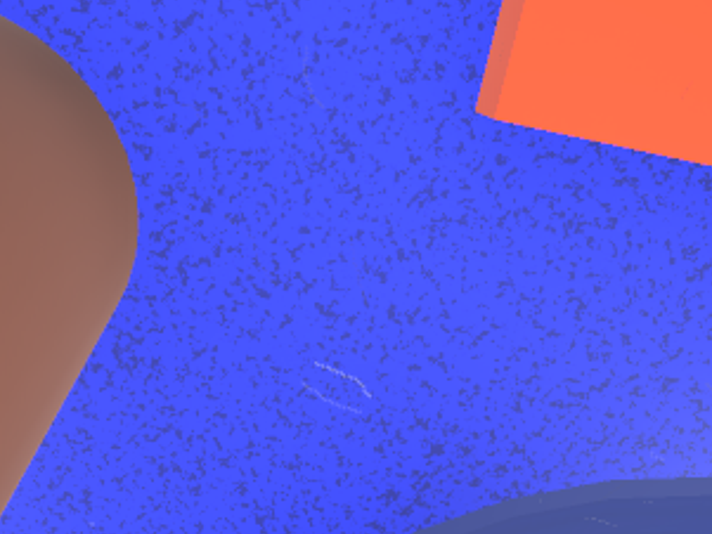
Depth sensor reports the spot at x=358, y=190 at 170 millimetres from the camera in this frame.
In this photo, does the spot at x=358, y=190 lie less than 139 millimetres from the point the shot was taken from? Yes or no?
No
